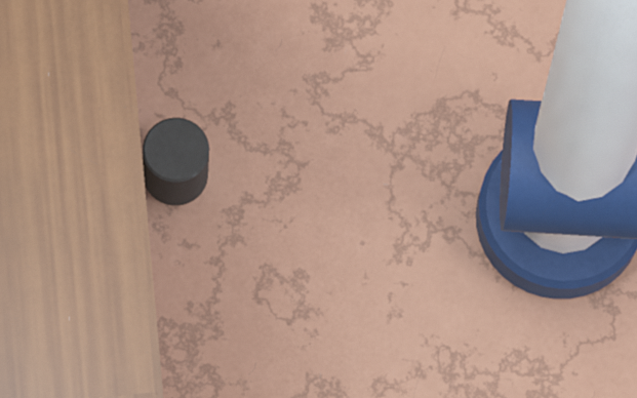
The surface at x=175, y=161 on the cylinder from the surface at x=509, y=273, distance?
22 cm
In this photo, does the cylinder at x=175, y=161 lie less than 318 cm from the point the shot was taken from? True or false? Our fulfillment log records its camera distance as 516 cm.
false
